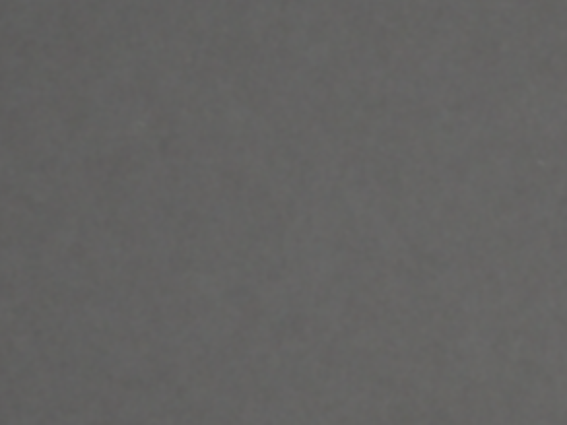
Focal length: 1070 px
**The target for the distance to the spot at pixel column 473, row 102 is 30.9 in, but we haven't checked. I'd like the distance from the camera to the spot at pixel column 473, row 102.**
around 20.4 in

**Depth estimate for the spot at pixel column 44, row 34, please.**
around 21 in

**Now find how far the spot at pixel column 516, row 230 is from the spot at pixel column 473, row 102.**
around 2.8 in

